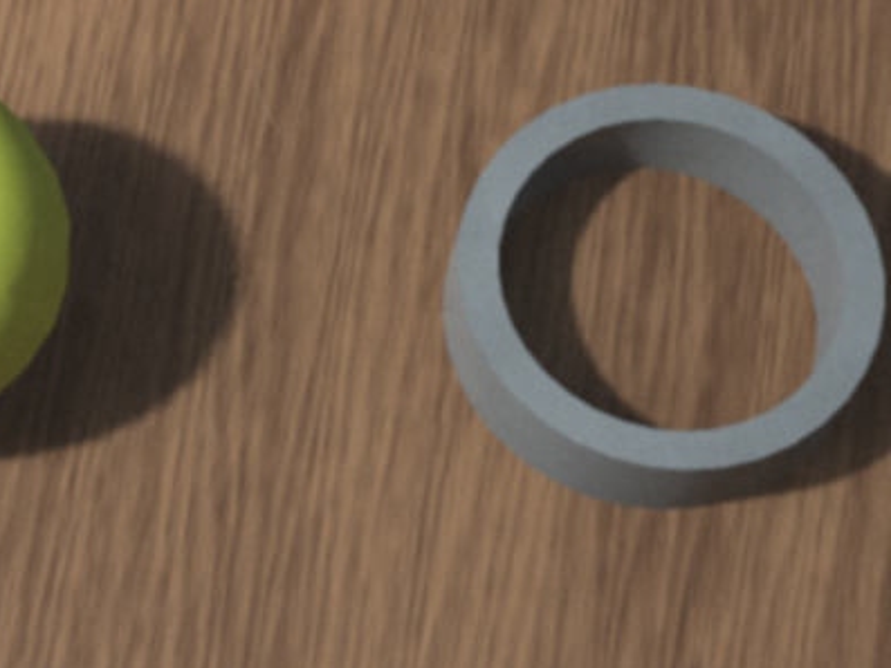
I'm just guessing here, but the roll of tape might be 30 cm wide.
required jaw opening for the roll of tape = 9 cm
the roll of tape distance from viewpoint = 74 cm
